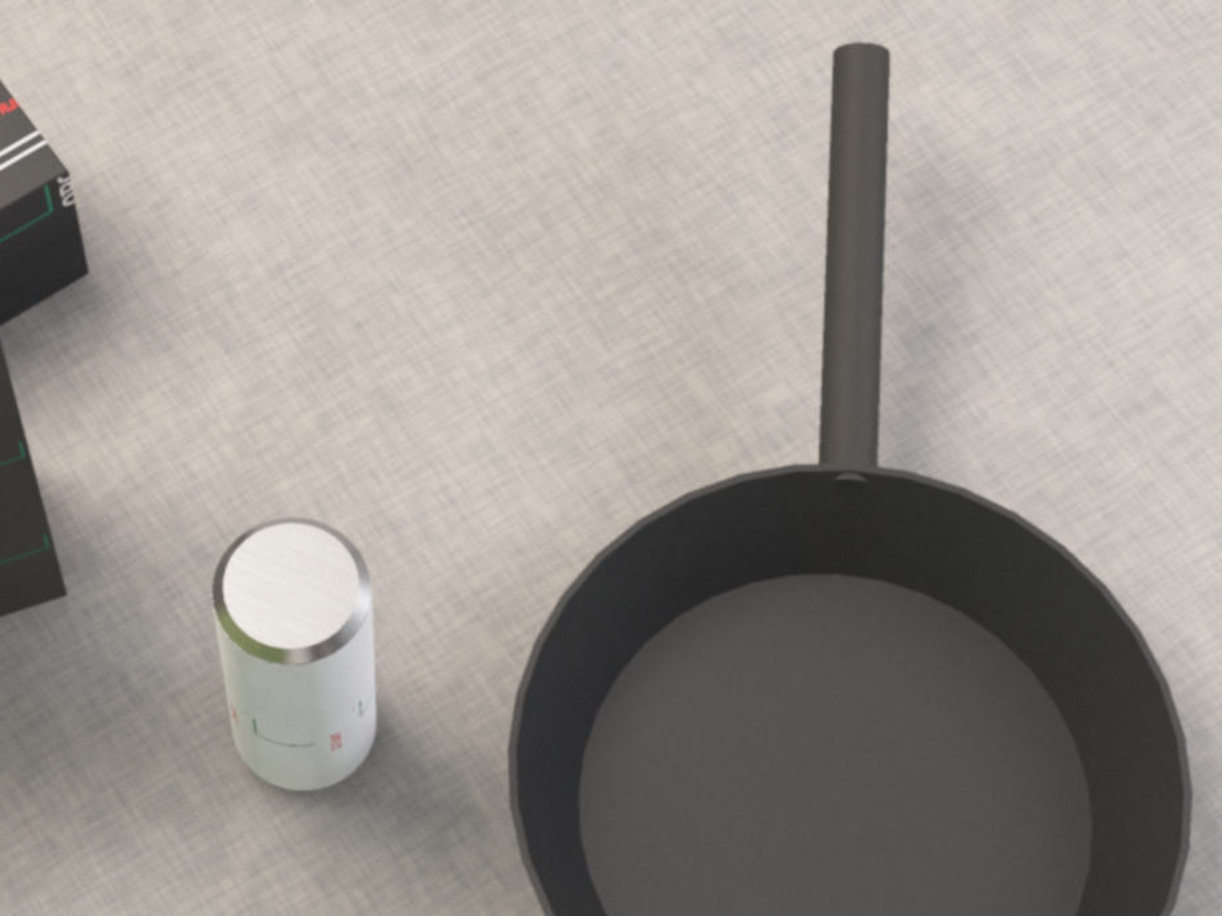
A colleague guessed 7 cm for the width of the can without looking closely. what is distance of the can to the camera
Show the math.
Actual size ≈ 5.1 cm
Endpoints: (222, 657), (373, 652)
Size in the image = √((373 − 222)² + (657 − 652)²) = 151 px
Focal length ≈ 3140 px
Distance = focal length × actual size / size in the image = 3140 × 5.1 / 151 = 106.1 cm
